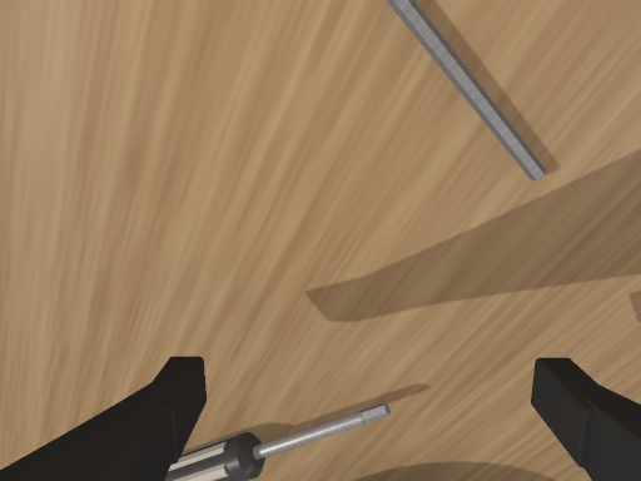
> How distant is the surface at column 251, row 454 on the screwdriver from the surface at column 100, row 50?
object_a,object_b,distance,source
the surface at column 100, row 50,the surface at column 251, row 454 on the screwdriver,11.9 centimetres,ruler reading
11.9 centimetres
